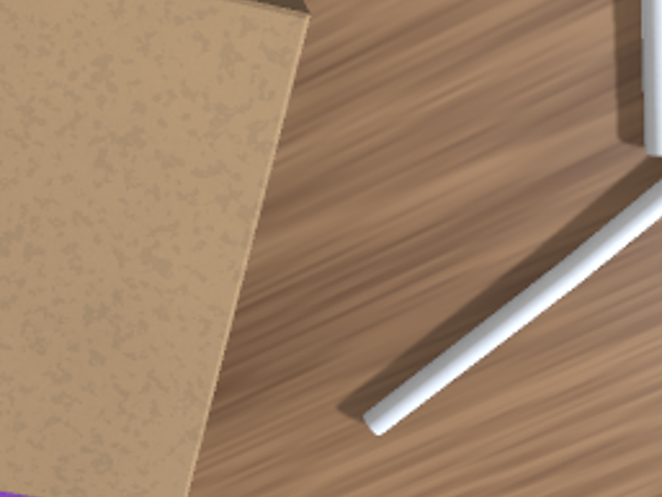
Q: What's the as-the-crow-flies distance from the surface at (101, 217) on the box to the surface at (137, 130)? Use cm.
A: ~1.6 cm
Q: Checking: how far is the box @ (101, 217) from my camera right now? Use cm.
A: ~18.5 cm
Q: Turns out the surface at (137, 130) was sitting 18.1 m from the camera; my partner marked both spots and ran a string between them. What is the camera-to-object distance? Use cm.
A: Roughly 18.1 cm. The 18.1 m figure must have the wrong number or unit.
